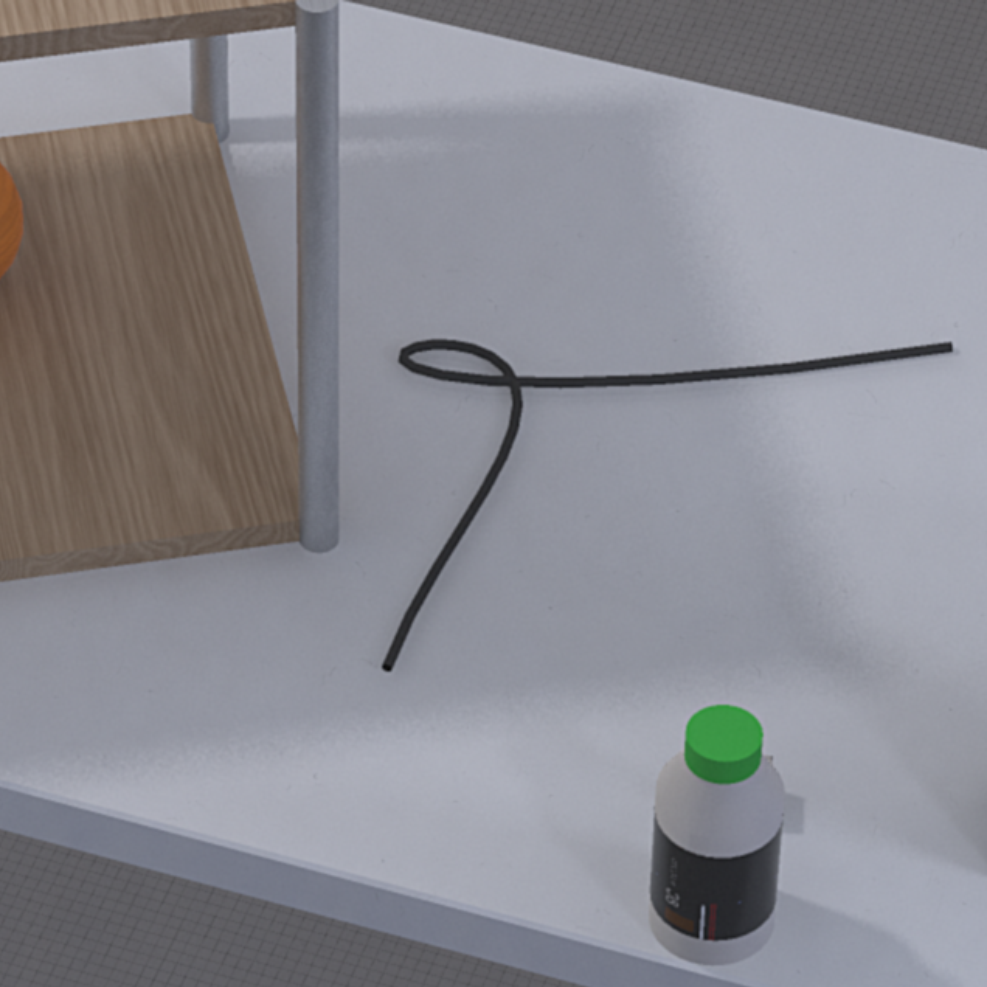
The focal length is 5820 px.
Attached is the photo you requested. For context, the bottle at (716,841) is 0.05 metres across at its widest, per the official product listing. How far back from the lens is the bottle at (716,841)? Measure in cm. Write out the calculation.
Actual size = 5.0 cm, as given
Edge pixels: (654, 830), (781, 839)
Size in the image = √((781 − 654)² + (839 − 830)²) = 127 px
Distance = focal length × actual size / size in the image = 5820 × 5.0 / 127 = 229.1 cm
